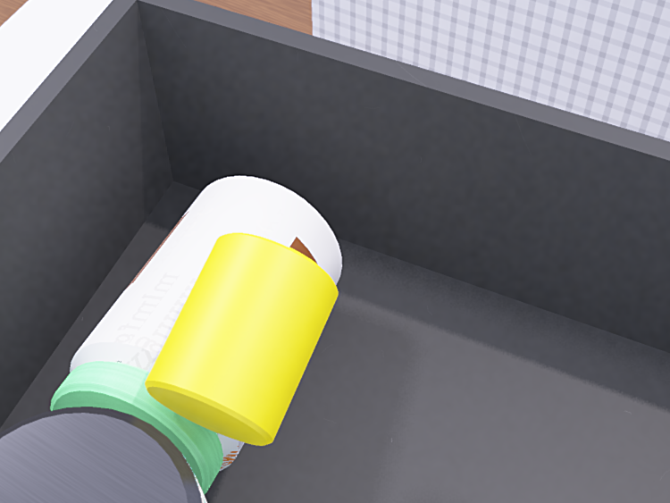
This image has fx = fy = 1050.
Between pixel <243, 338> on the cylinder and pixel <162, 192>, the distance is 21 centimeters.
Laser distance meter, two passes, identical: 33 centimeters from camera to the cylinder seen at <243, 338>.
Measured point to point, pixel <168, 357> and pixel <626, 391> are 22 centimeters apart.
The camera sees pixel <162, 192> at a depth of 52 centimeters.
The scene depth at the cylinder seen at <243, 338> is 33 centimeters.
